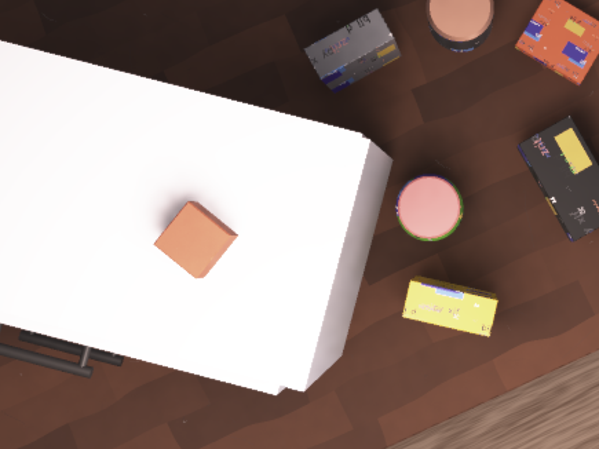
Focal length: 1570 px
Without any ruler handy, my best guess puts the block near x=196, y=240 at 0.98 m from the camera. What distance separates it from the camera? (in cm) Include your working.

Actual span ~ 5.2 cm
Edge pixels: (172, 220), (219, 258)
Span in the image = sqrt((219 - 172)**2 + (258 - 220)**2) = 60 px
Distance = focal length * actual span / span in the image = 1570 * 5.2 / 60 = 136.1 cm
